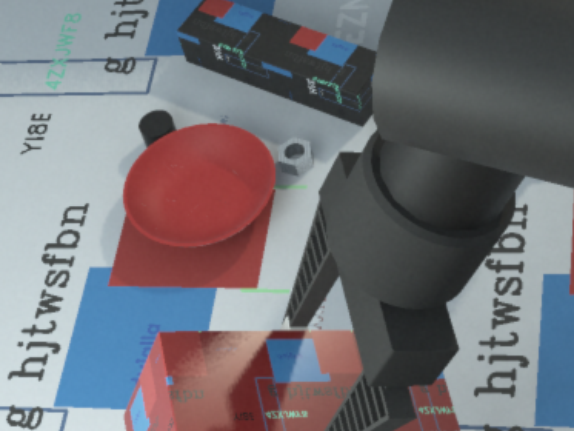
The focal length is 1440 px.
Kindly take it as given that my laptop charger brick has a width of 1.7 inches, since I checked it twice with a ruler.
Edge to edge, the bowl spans 4.8 inches.
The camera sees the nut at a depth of 44.1 inches.
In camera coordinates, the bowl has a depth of 44.9 inches.
